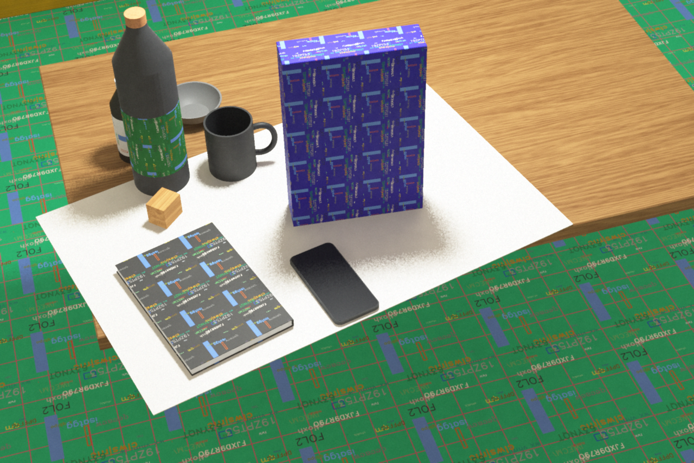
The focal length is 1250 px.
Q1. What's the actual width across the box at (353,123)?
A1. 0.7ft.

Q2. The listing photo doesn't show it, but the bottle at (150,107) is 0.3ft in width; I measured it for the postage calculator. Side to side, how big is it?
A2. 0.3ft.

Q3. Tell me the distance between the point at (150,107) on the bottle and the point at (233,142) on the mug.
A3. 0.5ft.

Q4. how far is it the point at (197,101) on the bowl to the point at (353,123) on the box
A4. 1.5ft.

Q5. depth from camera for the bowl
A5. 7.3ft.

